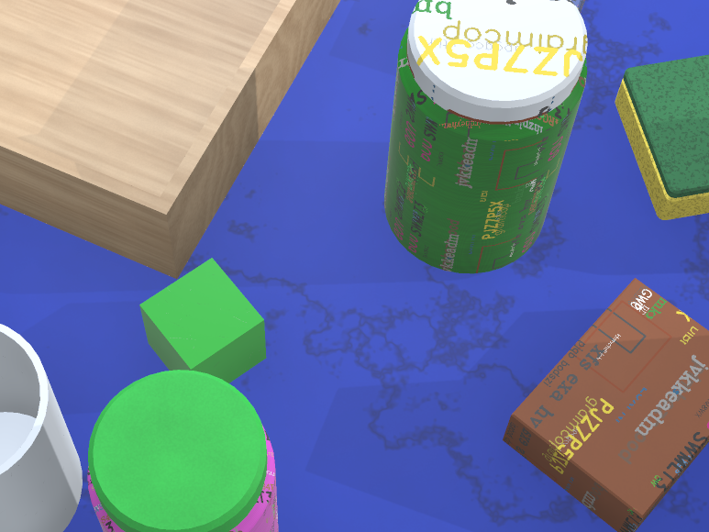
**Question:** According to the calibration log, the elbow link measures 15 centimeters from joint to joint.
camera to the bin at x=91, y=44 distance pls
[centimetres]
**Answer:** about 71.1 cm

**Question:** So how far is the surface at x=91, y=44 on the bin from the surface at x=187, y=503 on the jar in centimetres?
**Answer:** about 33.1 cm

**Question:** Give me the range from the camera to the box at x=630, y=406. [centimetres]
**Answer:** about 59.2 cm

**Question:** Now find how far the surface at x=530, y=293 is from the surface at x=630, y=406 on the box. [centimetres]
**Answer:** about 8.3 cm

